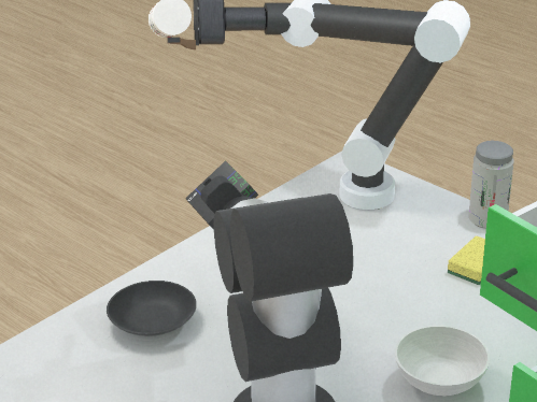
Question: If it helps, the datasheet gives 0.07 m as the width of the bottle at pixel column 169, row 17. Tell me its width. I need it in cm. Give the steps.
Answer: True size = 7.0 cm (your figure)
No estimate is needed, so the answer is 7.0 cm.
